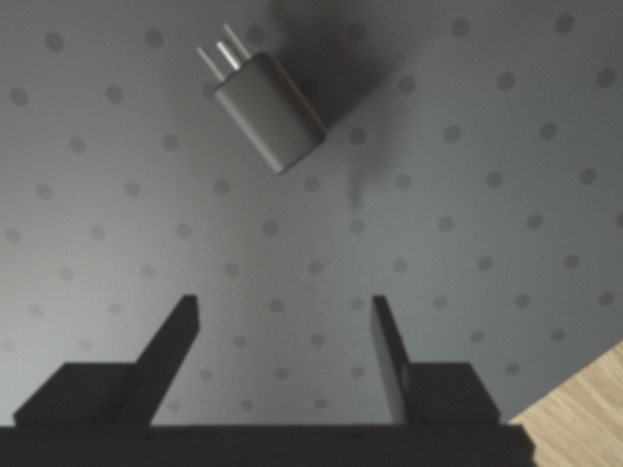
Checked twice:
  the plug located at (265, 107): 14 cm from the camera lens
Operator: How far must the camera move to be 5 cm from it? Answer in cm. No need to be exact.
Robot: That comes to 9 cm.
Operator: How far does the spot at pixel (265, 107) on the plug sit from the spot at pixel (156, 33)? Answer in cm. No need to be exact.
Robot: It comes to 7 cm.
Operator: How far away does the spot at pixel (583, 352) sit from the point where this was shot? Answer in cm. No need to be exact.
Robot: The depth is 21 cm.
